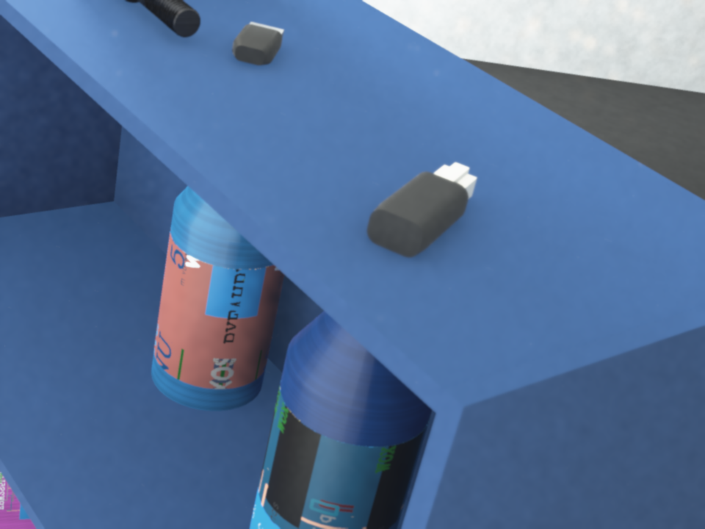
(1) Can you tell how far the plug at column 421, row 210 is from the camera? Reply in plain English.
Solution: The range from the camera to the plug at column 421, row 210 is 317 millimetres.
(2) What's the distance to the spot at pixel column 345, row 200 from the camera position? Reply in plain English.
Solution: Measured from the camera, the spot at pixel column 345, row 200 is 341 millimetres away.
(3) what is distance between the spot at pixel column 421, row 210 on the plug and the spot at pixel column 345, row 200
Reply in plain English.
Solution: Measured in 3D, the distance from the spot at pixel column 421, row 210 on the plug to the spot at pixel column 345, row 200 is 33 millimetres.
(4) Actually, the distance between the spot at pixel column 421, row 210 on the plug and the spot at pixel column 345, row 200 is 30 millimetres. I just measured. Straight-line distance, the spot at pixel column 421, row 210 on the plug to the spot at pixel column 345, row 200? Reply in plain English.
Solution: Between the spot at pixel column 421, row 210 on the plug and the spot at pixel column 345, row 200, the distance is 30 millimetres.
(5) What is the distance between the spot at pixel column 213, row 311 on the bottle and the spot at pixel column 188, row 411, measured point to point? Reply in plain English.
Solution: The direct distance between the spot at pixel column 213, row 311 on the bottle and the spot at pixel column 188, row 411 works out to 58 millimetres.
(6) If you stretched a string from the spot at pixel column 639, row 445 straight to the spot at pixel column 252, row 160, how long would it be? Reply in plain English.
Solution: The distance from the spot at pixel column 639, row 445 to the spot at pixel column 252, row 160 is 137 millimetres.
